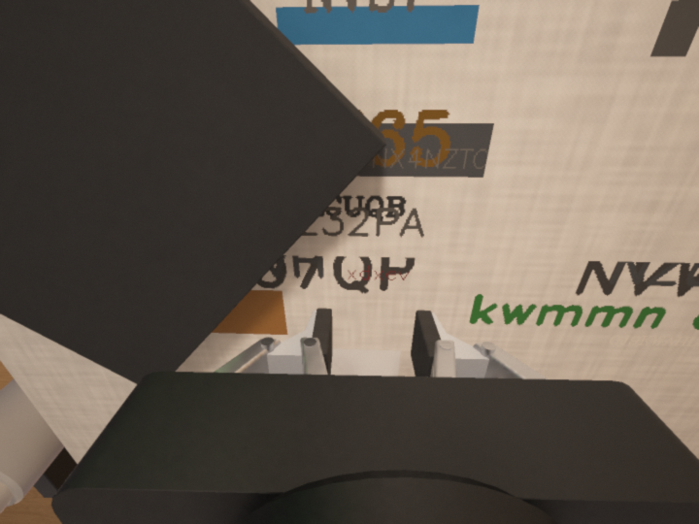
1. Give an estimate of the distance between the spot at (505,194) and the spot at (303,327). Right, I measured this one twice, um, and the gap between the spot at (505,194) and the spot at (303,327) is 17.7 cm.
17.7 cm
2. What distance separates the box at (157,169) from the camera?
roughly 17.8 cm
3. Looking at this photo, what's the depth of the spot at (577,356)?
roughly 27.3 cm
